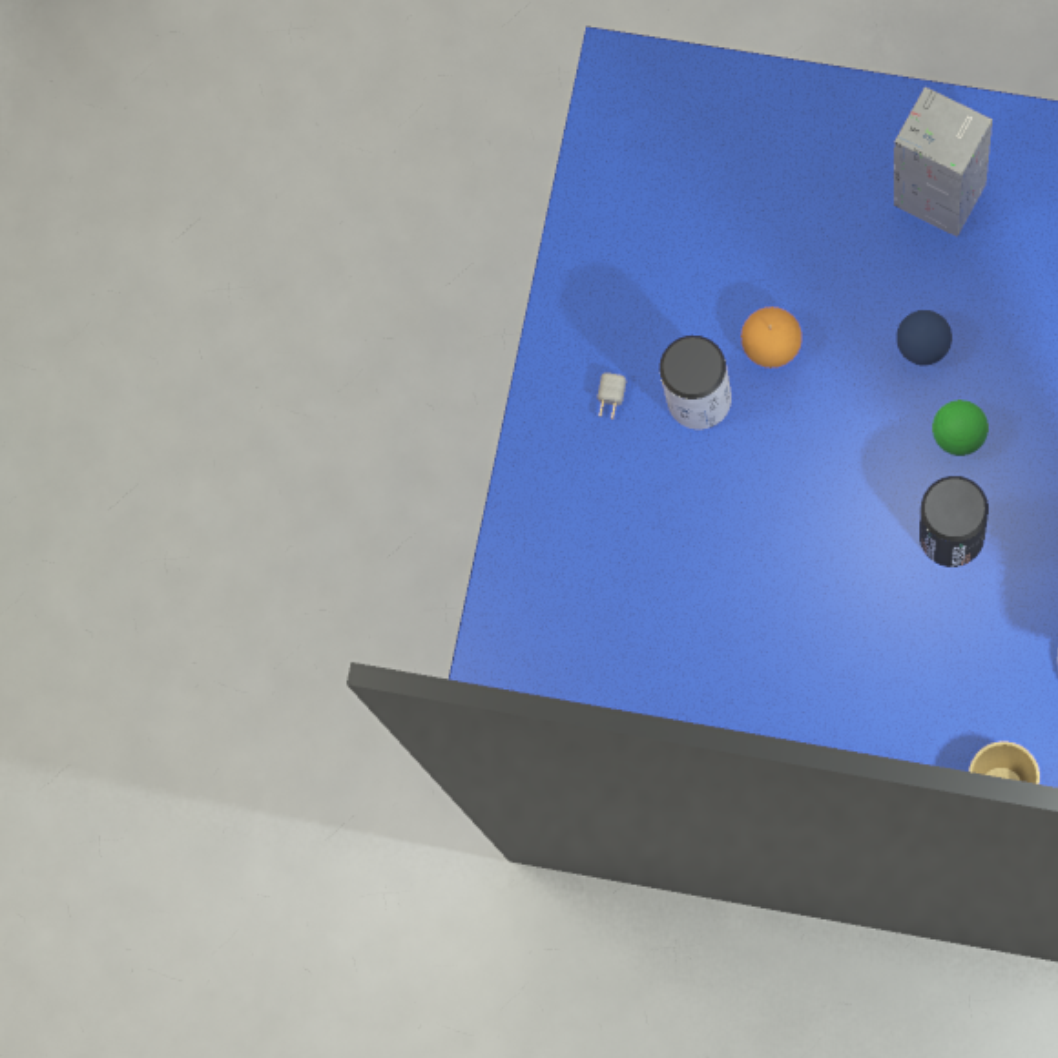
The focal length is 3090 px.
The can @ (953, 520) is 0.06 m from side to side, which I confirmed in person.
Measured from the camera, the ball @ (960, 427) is 2.92 m away.
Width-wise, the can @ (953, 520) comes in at 0.06 m.
